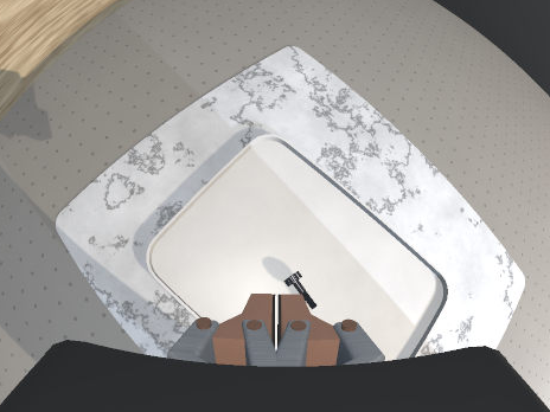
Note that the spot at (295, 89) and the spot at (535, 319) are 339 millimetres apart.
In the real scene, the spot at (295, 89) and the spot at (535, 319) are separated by 339 millimetres, point to point.
